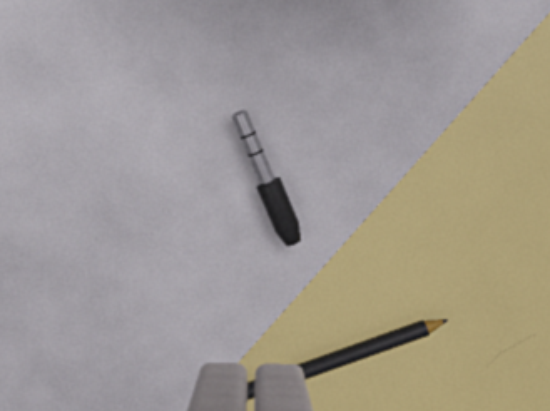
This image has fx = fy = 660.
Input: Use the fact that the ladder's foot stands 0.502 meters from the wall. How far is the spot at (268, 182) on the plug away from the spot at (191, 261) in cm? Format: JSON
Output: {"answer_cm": 4.7}
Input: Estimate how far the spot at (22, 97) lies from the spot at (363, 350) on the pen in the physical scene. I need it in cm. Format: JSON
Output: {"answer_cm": 16.9}
